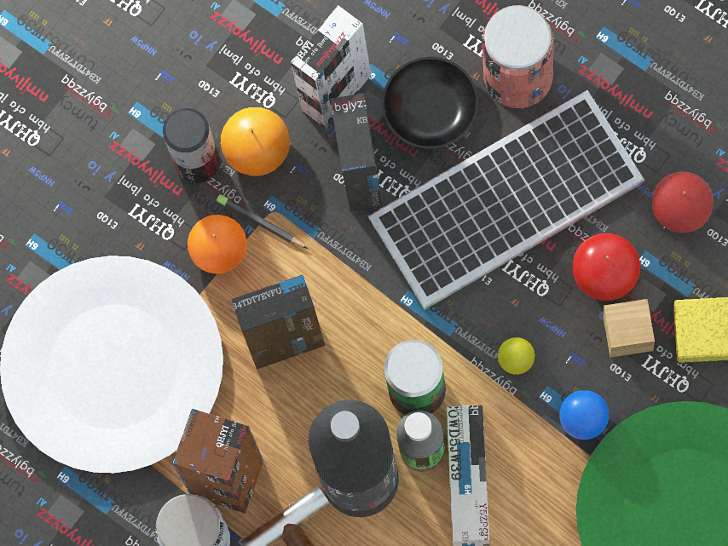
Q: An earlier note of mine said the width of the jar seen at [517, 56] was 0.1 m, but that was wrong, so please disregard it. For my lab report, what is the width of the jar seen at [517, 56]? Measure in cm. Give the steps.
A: Depth ≈ 361.9 cm
Endpoints: (482, 56), (552, 56)
Apparent size = 552 − 482 = 70 px
Focal length ≈ 3150 px
True size = depth × apparent size / focal length = 361.9 × 70 / 3150 = 8.0 cm
